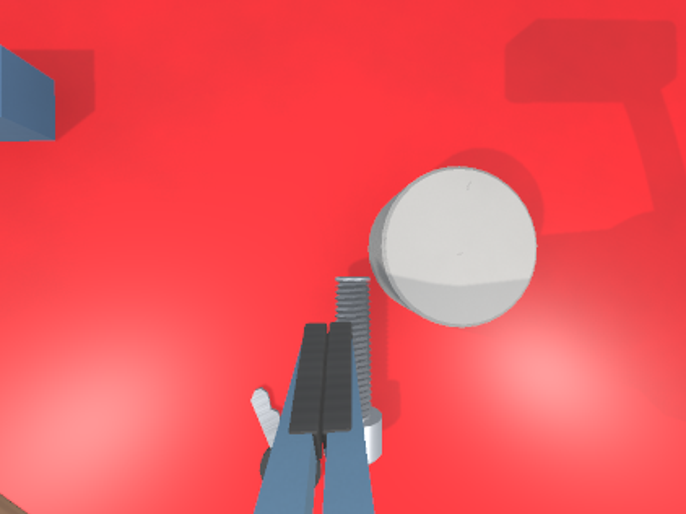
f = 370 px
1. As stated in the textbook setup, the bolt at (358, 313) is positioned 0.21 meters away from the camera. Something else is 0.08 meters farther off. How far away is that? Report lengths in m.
0.29
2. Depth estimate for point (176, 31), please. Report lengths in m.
0.227
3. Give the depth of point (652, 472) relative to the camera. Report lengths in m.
0.245
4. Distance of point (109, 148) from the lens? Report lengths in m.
0.225
